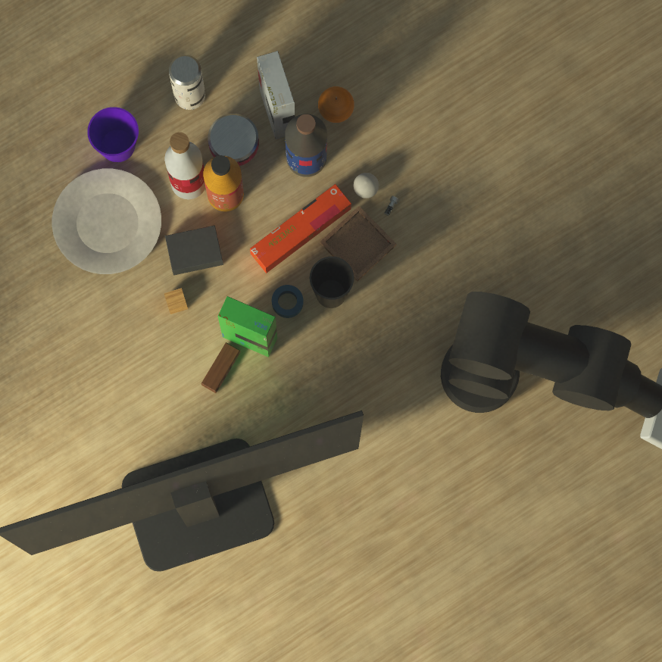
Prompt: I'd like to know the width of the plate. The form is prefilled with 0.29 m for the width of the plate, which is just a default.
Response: About 0.18 m.

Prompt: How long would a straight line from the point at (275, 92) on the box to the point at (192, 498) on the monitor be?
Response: Looks like 0.69 m.

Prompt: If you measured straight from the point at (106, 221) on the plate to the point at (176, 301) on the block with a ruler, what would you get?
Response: About 0.19 m, straight-line.

